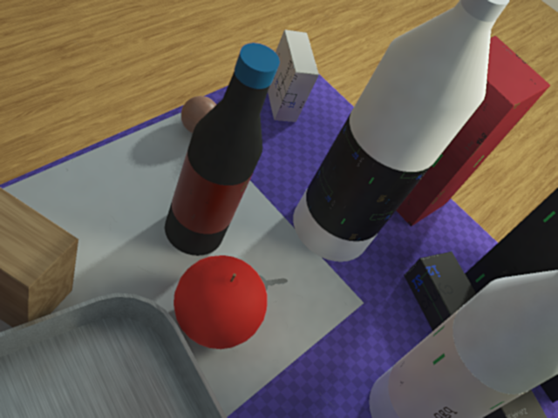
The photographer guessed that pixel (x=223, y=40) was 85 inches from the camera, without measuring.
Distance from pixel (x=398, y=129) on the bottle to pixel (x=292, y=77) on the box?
roughly 9 inches
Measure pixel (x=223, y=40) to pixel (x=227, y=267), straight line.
approx 75 inches
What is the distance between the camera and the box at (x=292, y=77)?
It's 28 inches away.
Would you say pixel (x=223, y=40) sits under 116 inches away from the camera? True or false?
true
